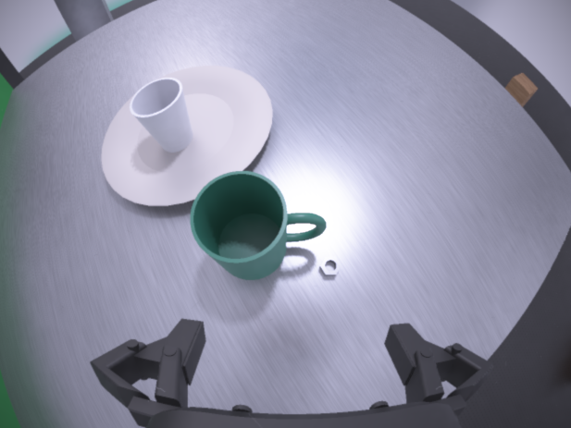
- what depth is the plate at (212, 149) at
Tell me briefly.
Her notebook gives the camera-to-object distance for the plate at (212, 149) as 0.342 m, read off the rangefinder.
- 0.342 m, as you mentioned.
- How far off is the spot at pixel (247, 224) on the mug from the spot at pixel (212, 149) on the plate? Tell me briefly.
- I get 0.121 m.
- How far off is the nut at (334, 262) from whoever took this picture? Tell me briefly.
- It's 0.283 m away.
